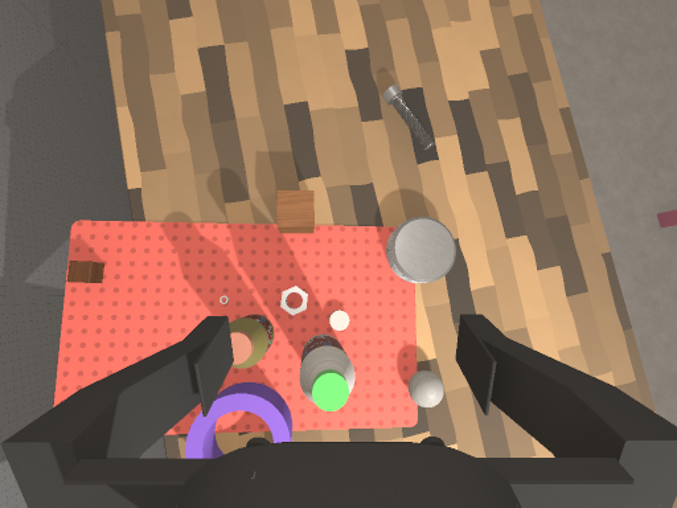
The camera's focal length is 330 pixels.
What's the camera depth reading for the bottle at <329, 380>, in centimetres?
around 27.1 cm
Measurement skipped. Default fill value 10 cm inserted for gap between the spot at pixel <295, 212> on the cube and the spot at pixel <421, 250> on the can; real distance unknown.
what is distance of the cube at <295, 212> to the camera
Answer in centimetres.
around 40.1 cm
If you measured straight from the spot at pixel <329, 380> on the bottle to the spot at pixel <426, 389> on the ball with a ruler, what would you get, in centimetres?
around 17.5 cm
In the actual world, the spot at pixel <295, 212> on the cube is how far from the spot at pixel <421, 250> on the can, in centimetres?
around 16.3 cm
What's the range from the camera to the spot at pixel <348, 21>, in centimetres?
around 48.7 cm
